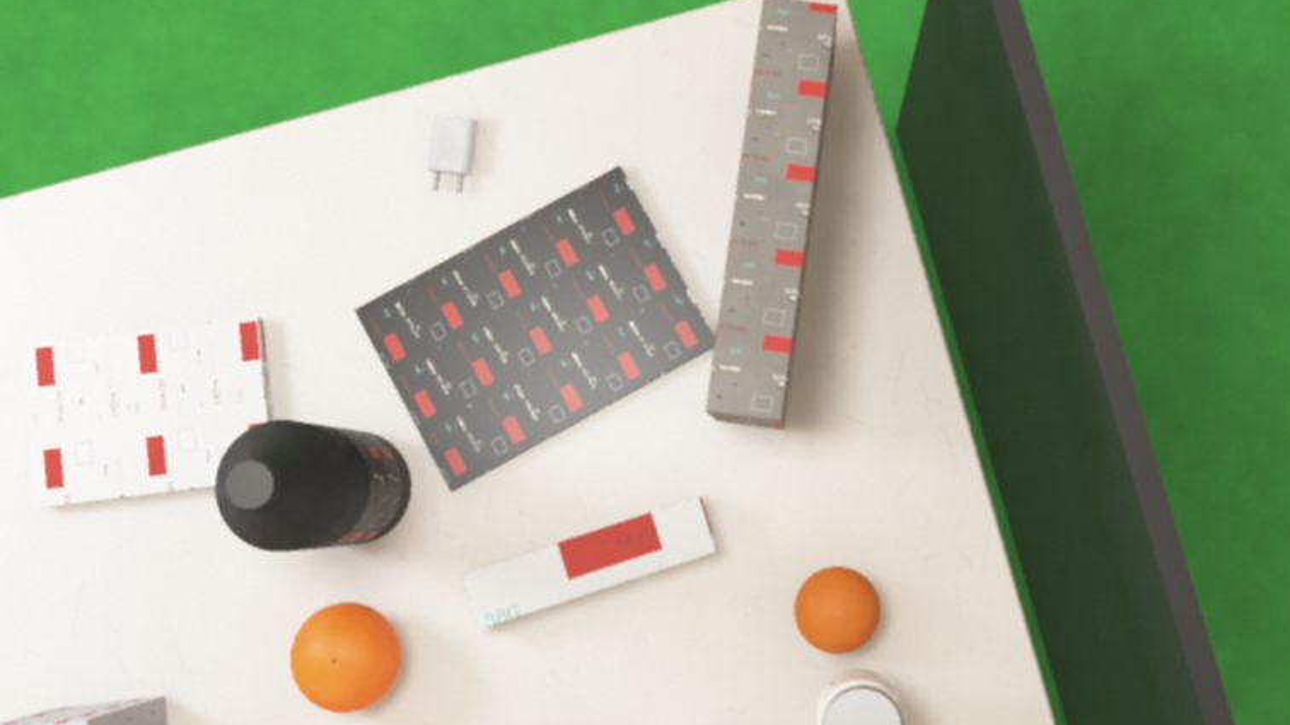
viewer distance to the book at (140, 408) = 1.62 meters
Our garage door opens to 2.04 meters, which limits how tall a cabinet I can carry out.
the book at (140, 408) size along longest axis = 0.19 meters
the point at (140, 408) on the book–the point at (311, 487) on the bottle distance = 0.32 meters
